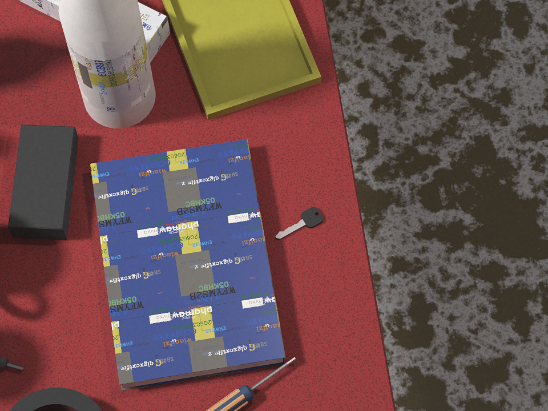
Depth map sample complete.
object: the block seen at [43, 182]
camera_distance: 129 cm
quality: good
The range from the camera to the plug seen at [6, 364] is 125 cm.
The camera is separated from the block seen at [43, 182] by 129 cm.
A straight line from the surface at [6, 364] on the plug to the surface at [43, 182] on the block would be 14 cm long.
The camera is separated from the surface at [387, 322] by 196 cm.
